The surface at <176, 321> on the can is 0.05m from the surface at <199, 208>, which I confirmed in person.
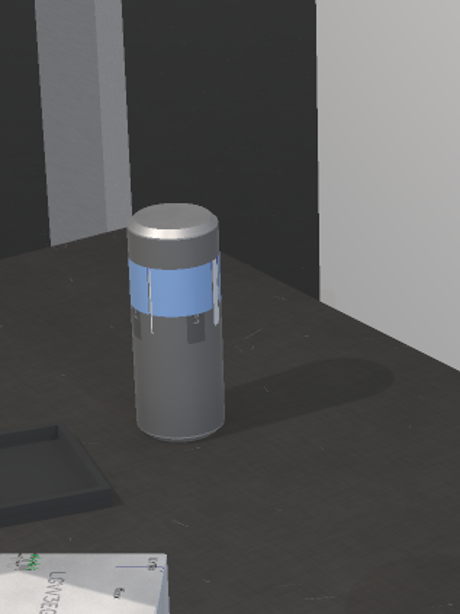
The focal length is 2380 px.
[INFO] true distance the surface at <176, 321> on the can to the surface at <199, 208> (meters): 0.05
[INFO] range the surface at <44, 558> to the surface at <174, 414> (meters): 0.25
